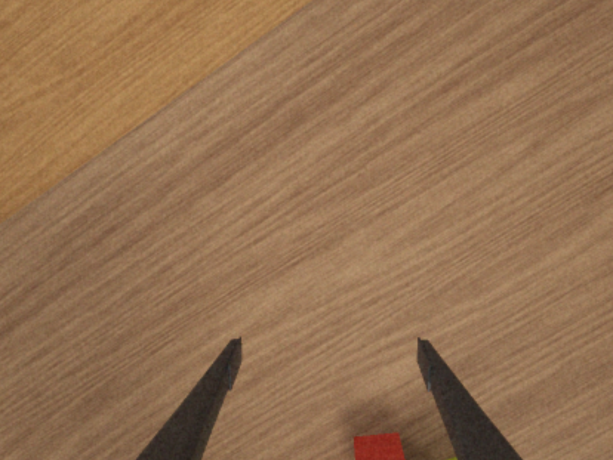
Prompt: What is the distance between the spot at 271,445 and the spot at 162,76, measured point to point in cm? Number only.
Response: 96

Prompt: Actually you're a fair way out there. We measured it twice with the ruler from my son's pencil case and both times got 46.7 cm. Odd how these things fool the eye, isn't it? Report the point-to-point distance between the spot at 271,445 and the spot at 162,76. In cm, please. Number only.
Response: 46.7

